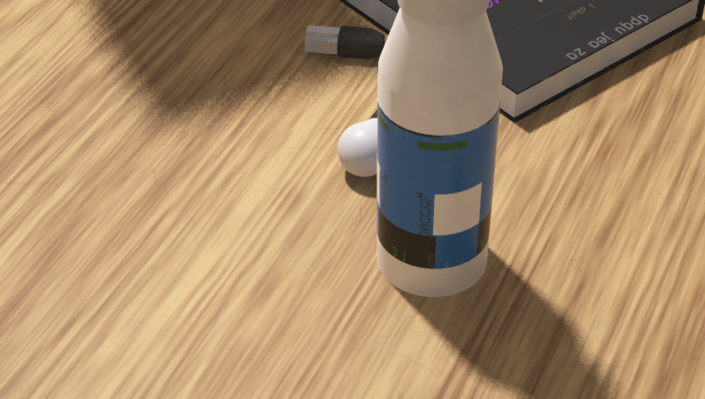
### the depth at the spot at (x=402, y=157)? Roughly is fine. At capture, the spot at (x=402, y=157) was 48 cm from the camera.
48 cm.

